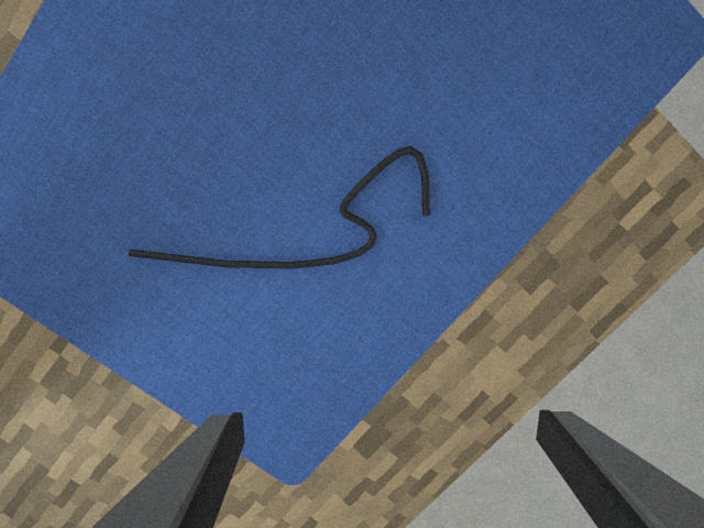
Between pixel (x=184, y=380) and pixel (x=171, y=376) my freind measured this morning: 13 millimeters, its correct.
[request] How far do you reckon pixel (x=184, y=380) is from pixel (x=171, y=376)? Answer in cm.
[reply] 1.3 centimeters
